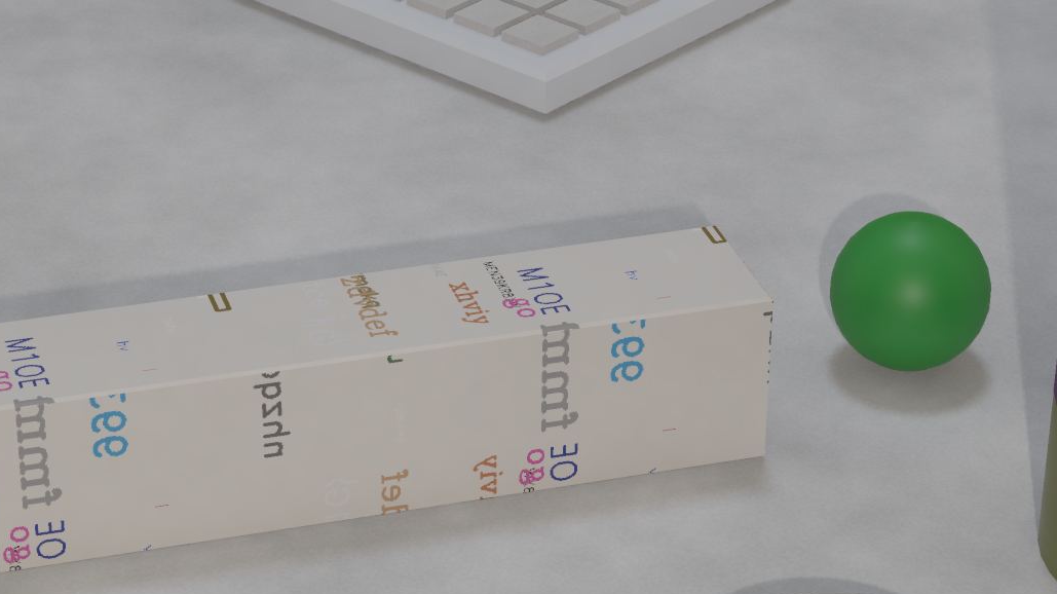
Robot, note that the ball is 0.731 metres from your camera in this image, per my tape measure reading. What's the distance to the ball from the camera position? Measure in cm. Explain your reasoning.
Depth = 73.1 cm (your figure)
No estimate is needed, so the answer is 73.1 cm.
